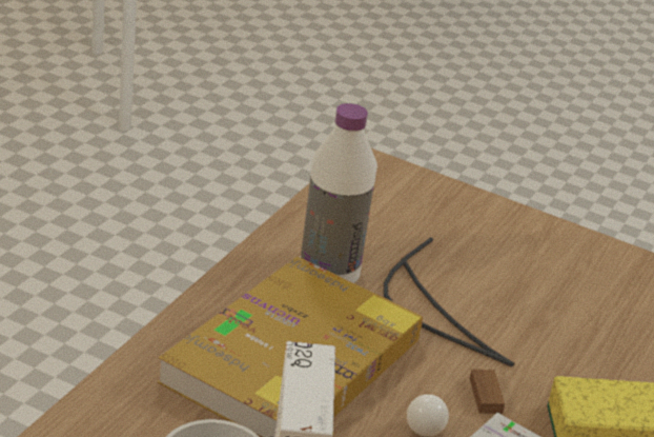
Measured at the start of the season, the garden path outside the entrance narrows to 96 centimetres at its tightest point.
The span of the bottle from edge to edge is 6 centimetres.
